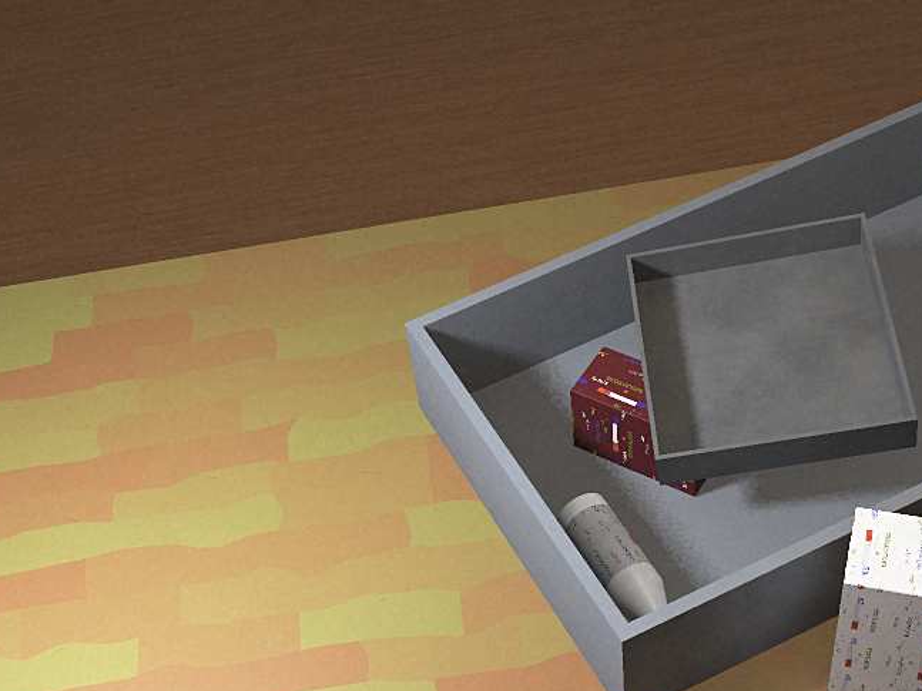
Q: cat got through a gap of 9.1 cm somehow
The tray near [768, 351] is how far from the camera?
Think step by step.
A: Actual span: about 21.9 cm
Edge pixels: (644, 367), (894, 329)
Span in the image = sqrt((894 - 644)^2 + (367 - 329)^2) = 253 px
Focal length: about 1620 px
Depth = focal length * actual span / span in the image = 1620 * 21.9 / 253 = 140.2 cm
